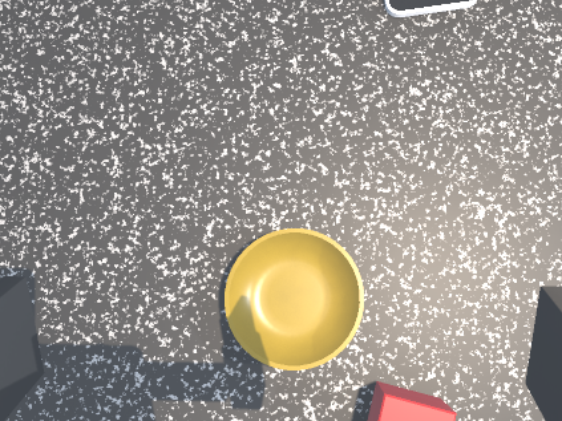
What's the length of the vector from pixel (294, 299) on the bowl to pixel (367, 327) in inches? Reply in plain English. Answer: Going straight from pixel (294, 299) on the bowl to pixel (367, 327) covers 2.2 inches.
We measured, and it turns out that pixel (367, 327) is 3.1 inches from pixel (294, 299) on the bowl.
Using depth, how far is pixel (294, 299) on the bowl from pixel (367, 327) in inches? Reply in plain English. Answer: Straight-line distance, pixel (294, 299) on the bowl to pixel (367, 327): 3.1 inches.
